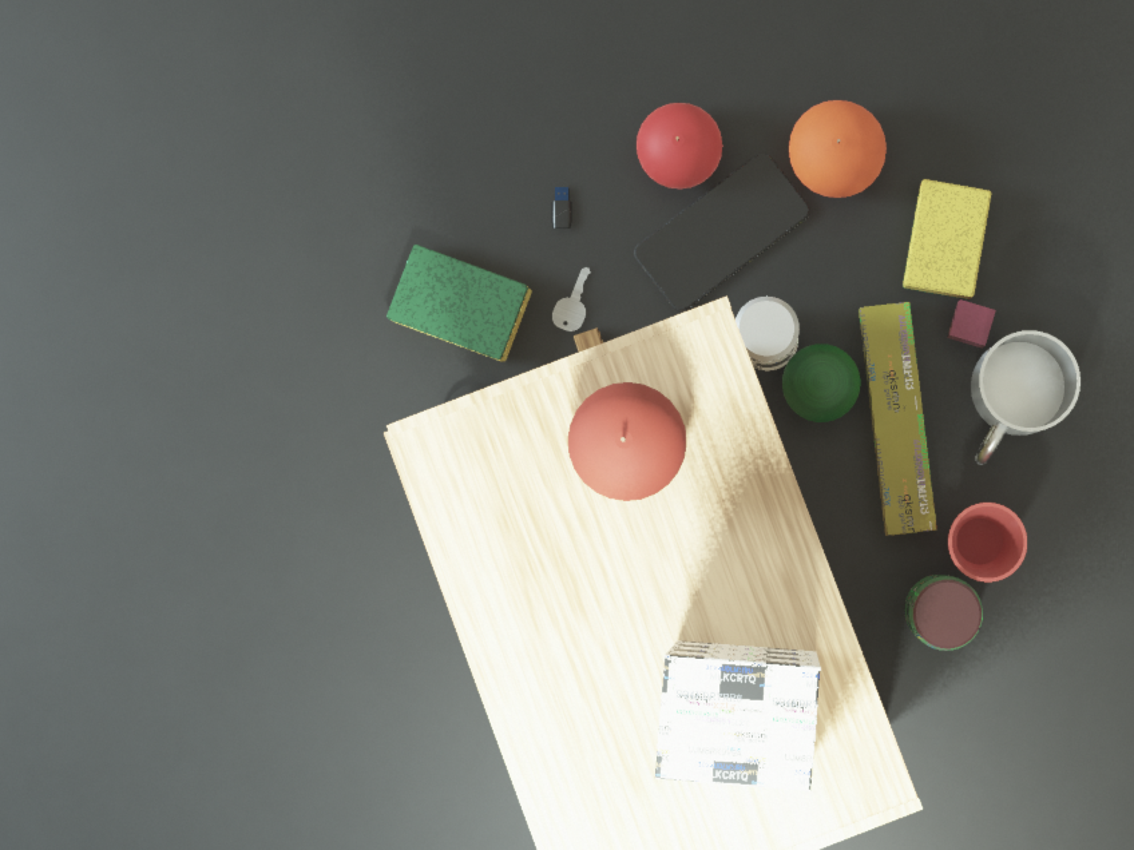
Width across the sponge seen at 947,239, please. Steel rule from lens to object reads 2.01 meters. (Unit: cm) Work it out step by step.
Depth ≈ 201.0 cm (as stated)
Endpoints: (913, 233), (982, 245)
Size in pixels = sqrt((982 - 913)^2 + (245 - 233)^2) = 70 px
Focal length ≈ 2500 px
Physical size = depth * size in pixels / focal length = 201.0 * 70 / 2500 = 5.6 cm
